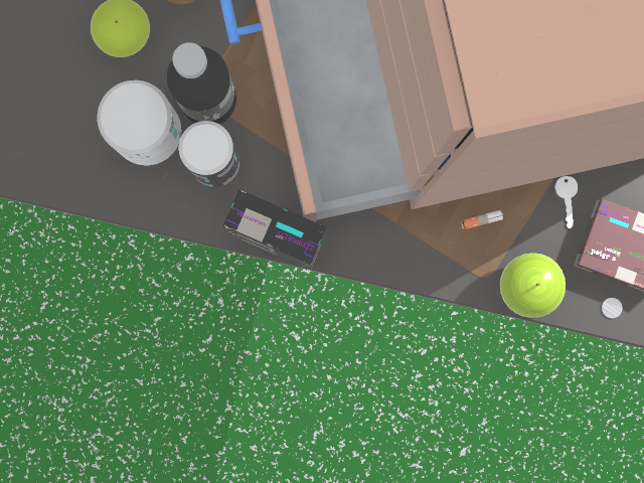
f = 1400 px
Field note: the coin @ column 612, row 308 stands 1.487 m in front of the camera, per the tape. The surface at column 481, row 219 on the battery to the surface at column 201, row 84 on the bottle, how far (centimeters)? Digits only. 34.9
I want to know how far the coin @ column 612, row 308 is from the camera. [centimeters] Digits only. 148.7
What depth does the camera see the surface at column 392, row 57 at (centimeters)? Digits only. 120.8
